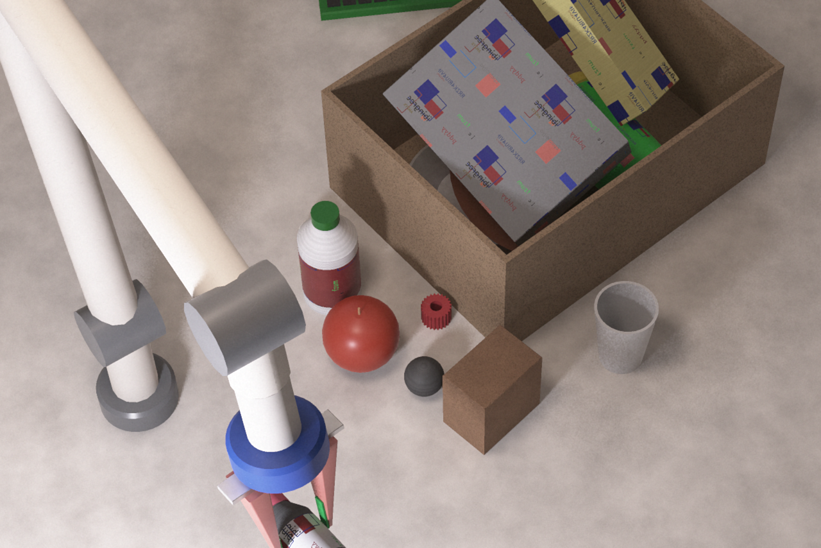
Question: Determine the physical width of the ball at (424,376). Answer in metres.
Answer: 0.04 m

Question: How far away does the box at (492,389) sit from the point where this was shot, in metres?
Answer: 1.99 m

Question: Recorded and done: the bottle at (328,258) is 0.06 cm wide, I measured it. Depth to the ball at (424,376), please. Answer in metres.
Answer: 2.06 m

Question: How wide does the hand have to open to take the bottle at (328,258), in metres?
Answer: Roughly 0.06 m. The 0.06 cm figure must have the wrong number or unit.

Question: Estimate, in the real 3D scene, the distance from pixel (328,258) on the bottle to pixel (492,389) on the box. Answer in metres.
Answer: 0.23 m

